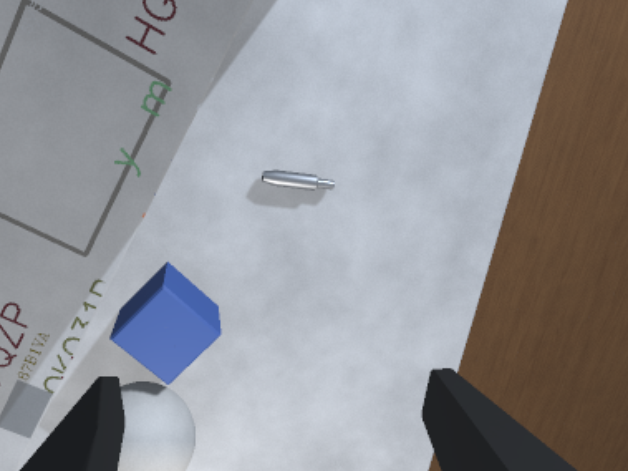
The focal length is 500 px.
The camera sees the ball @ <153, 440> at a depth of 0.252 m.
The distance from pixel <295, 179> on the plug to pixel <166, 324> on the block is 0.106 m.
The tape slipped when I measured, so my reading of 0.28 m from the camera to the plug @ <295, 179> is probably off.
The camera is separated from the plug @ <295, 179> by 0.284 m.
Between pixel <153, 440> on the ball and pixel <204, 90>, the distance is 0.182 m.
